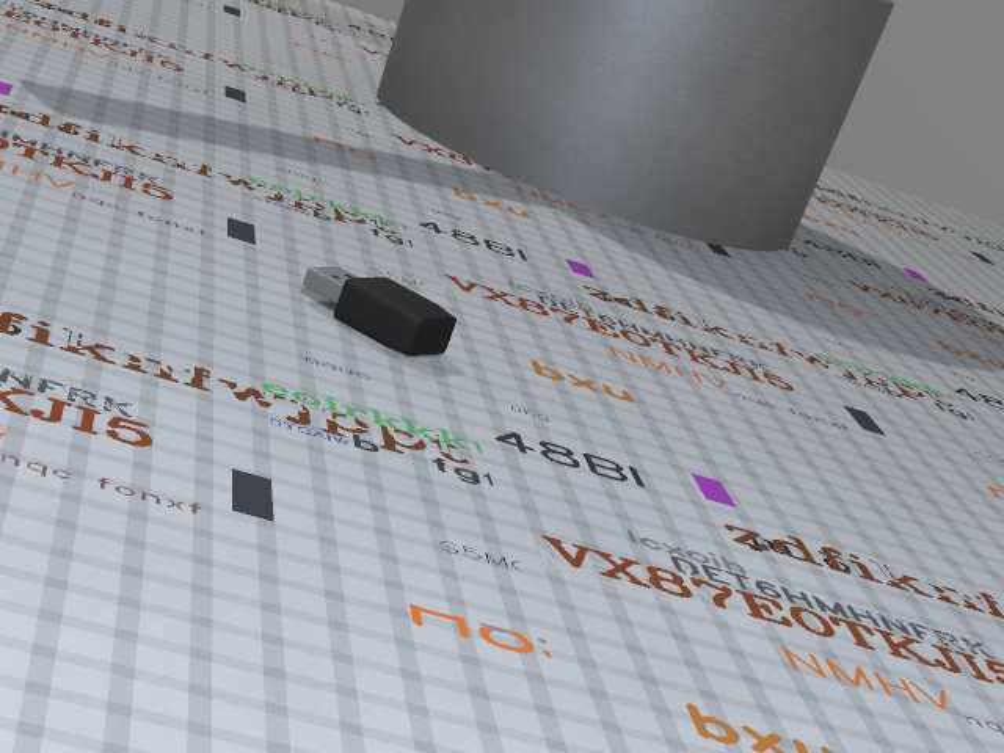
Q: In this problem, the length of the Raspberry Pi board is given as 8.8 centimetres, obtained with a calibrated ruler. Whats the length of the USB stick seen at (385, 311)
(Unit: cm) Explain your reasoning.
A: Depth ~ 46.2 cm
Edges: (307, 269), (447, 344)
Size in pixels = sqrt((447 - 307)**2 + (344 - 269)**2) = 159 px
Focal length ~ 2050 px
Real size = depth * size in pixels / focal length = 46.2 * 159 / 2050 = 3.6 cm
